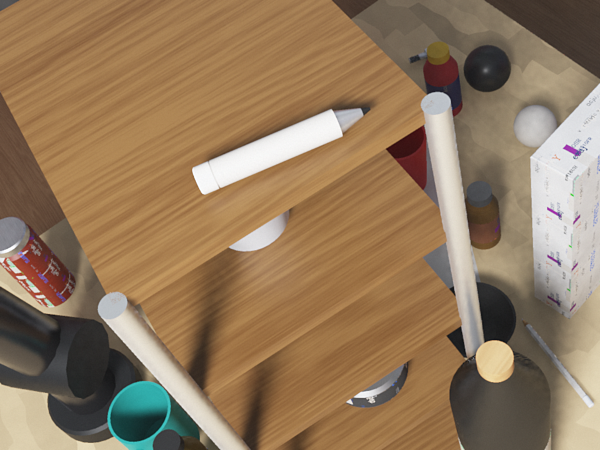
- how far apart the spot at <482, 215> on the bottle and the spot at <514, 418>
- ~37.2cm.
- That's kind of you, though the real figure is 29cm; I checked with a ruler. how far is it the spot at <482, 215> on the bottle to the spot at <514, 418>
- 29cm.
